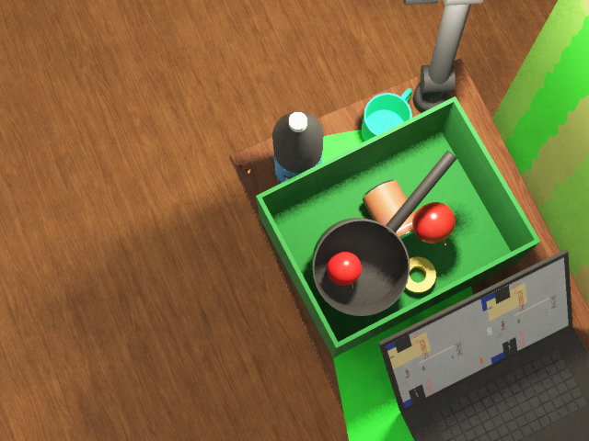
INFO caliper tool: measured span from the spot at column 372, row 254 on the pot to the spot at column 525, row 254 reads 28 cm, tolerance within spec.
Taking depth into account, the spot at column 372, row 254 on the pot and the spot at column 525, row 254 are 28 cm apart.
